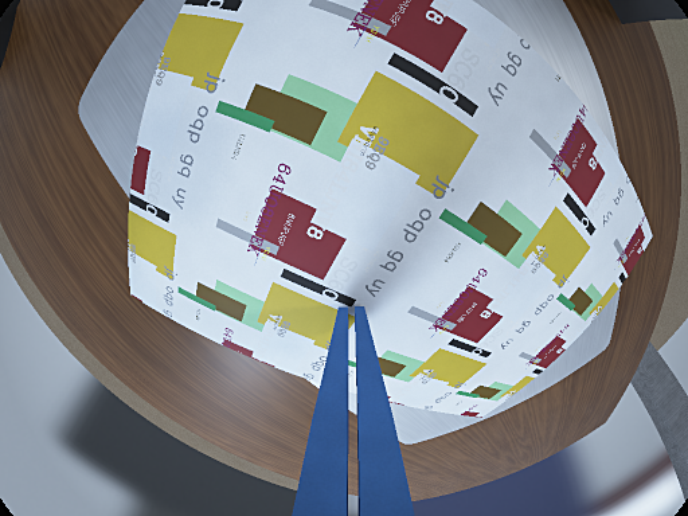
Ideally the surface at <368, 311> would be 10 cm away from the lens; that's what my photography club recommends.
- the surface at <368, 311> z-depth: 12 cm
